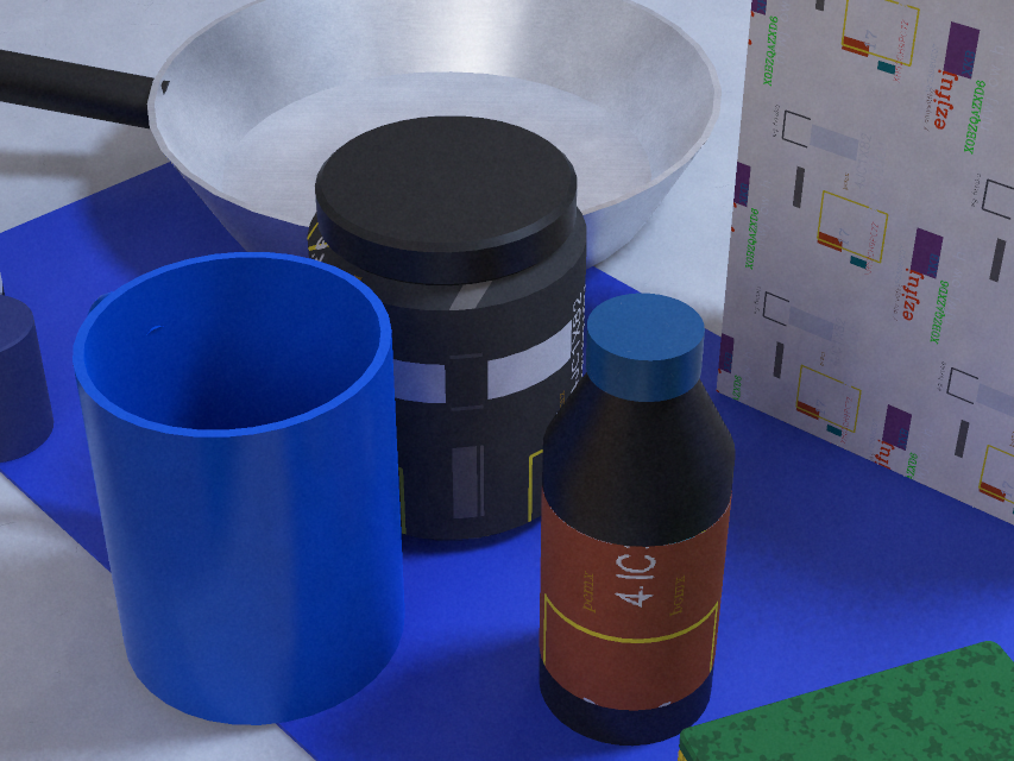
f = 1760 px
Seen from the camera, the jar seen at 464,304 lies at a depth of 518 millimeters.
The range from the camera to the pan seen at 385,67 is 837 millimeters.
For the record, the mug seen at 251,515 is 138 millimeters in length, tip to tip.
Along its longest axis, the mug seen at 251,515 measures 138 millimeters.
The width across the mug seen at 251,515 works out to 84 millimeters.
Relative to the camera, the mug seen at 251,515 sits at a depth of 468 millimeters.
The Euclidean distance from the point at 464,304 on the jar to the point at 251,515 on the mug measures 95 millimeters.
